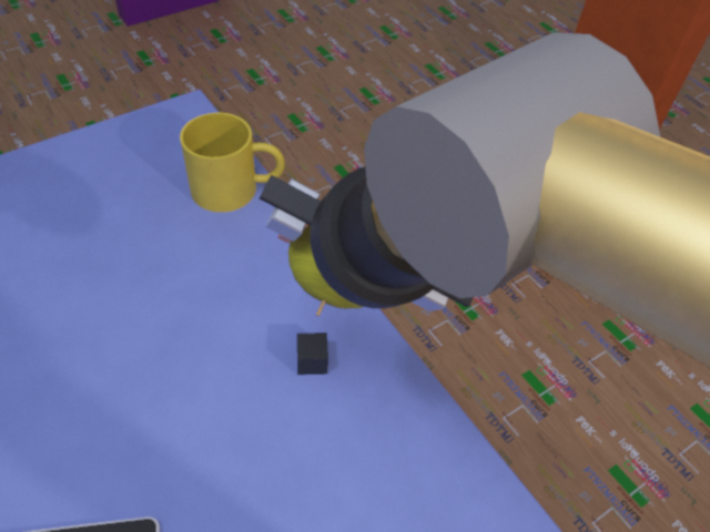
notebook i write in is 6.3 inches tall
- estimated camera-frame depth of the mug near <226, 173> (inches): 29.8
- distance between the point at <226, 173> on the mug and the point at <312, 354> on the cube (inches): 9.5
